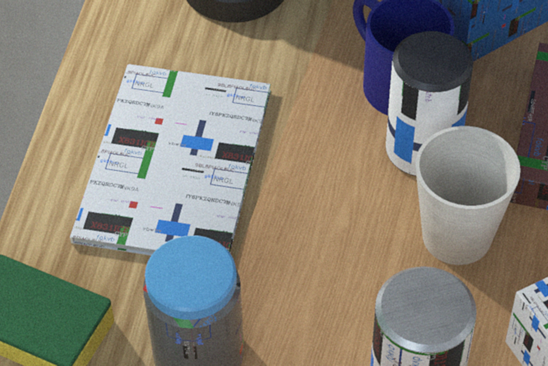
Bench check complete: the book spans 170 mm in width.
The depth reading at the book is 1604 mm.
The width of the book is 170 mm.
